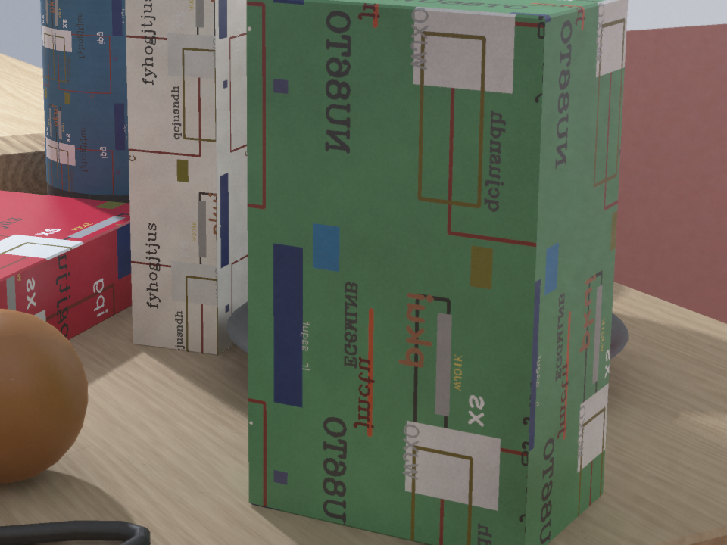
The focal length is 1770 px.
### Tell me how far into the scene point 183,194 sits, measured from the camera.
The depth of point 183,194 is 0.701 m.

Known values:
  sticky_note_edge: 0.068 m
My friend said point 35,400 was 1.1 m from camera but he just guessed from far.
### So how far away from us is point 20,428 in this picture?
Measured from the camera, point 20,428 is 0.552 m away.

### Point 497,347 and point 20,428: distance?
The direct distance between point 497,347 and point 20,428 works out to 0.155 m.

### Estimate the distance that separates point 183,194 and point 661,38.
In the real scene, point 183,194 and point 661,38 are separated by 5.841 m, point to point.

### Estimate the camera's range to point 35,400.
The camera sees point 35,400 at a depth of 0.554 m.

